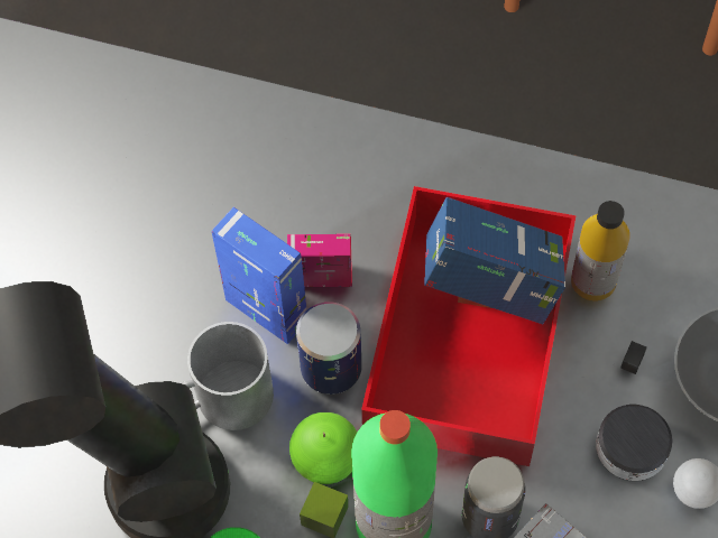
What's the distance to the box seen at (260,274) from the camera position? ~1.83 m.
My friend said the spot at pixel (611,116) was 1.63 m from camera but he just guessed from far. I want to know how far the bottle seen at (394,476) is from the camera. ~1.62 m.
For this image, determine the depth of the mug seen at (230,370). ~1.95 m.
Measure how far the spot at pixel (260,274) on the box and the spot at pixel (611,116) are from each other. ~1.3 m.
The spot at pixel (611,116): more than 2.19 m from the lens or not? Yes.
